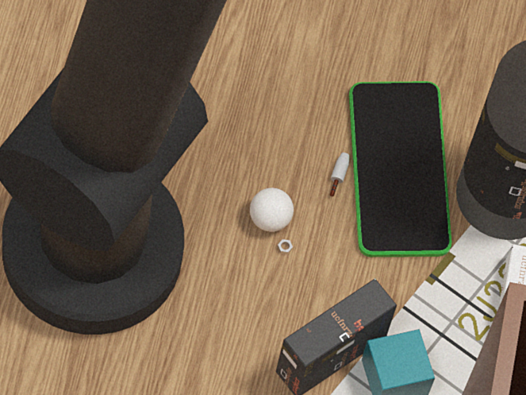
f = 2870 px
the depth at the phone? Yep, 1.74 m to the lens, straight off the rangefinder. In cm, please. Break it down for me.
Depth = 174.0 cm (from the question)
There's nothing to calculate: the depth is 174.0 cm.
